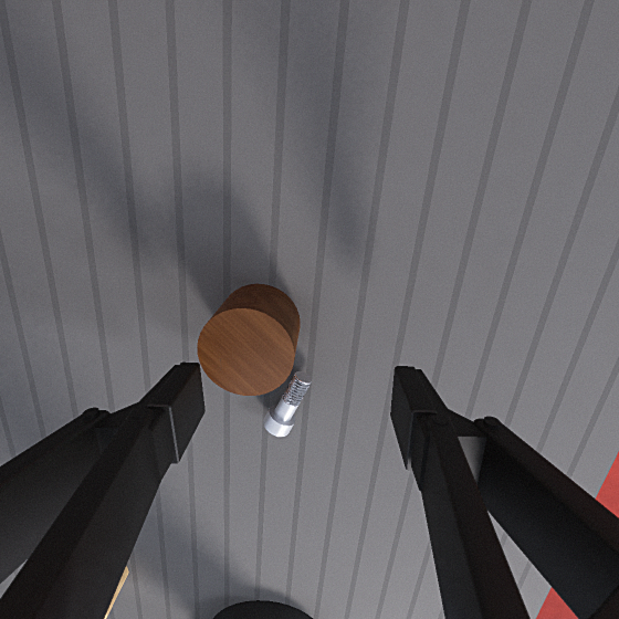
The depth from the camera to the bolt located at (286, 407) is 182 mm.
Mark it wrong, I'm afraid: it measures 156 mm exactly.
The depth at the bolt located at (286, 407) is 156 mm.
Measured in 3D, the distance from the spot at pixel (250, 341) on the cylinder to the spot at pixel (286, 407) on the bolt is 46 mm.
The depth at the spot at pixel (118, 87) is 125 mm.
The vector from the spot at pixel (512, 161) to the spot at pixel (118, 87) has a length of 142 mm.
